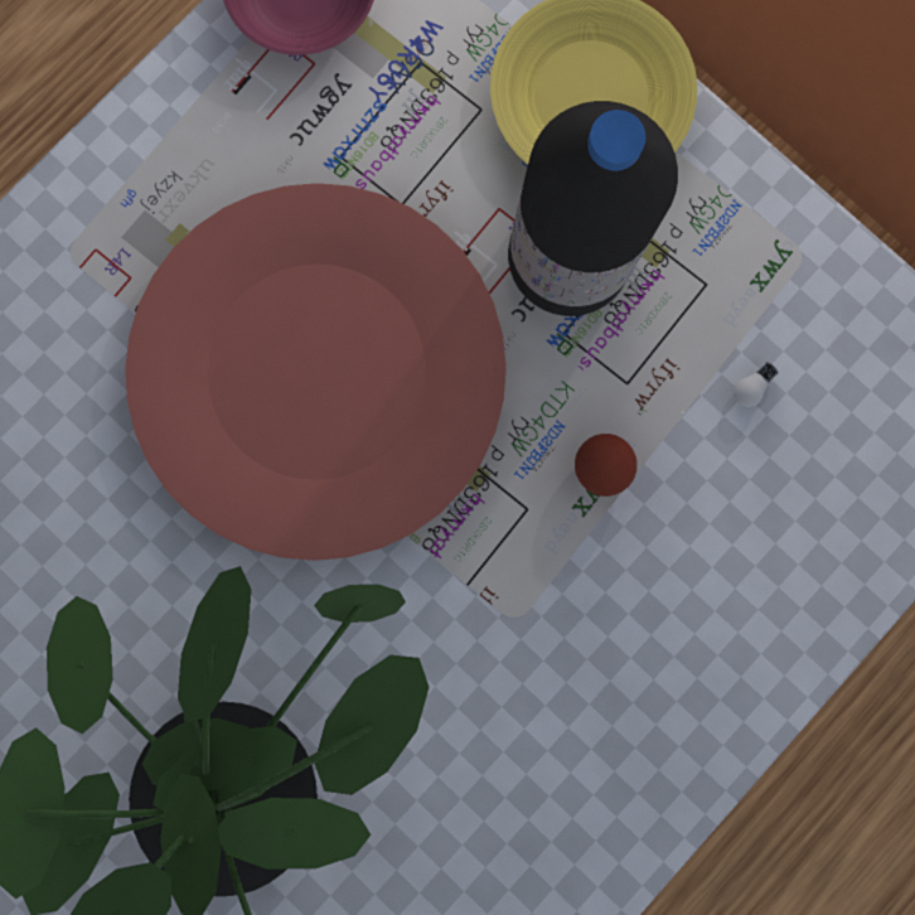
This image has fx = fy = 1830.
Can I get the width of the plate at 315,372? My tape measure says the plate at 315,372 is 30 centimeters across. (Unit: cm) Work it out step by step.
Physical size ~ 30.0 cm, as given
There's nothing to calculate: the width is 30.0 cm.
